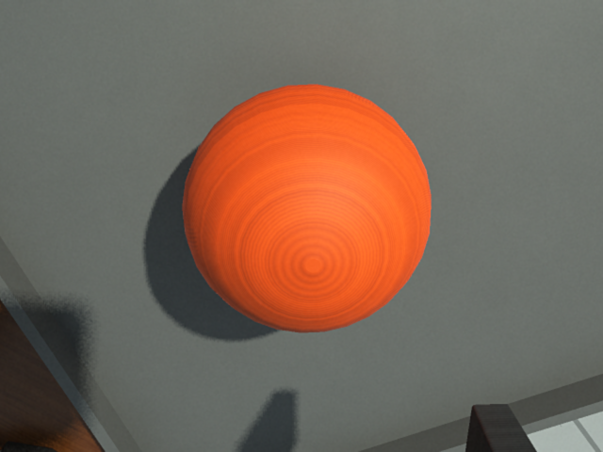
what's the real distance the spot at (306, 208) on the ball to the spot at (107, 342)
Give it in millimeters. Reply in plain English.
About 106 millimetres apart.
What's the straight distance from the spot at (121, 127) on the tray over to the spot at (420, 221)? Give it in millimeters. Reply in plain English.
Estimated: 86 millimetres.
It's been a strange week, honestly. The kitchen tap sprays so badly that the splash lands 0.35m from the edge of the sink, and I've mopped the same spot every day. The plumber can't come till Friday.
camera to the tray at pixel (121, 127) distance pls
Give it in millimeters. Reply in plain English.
It's 170 millimetres away.
